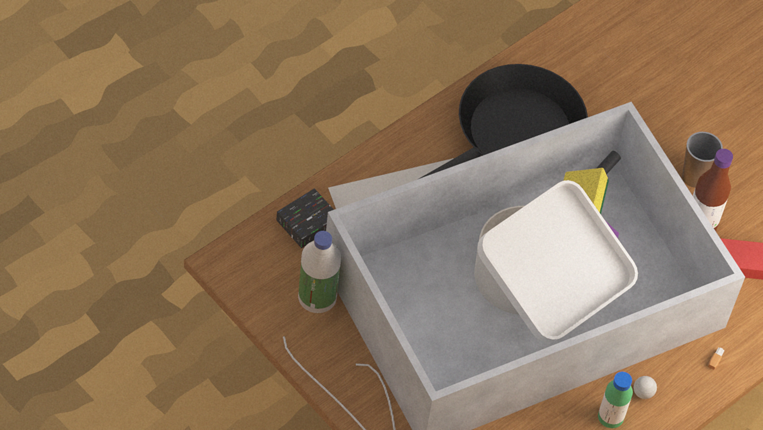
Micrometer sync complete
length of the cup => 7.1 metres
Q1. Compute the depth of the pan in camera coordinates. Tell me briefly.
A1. Depth: 4.34 metres.

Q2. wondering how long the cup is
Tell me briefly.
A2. Roughly 0.1 metres. The 7.1 metres figure must have the wrong number or unit.

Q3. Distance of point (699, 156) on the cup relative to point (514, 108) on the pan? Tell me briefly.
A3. 0.35 metres

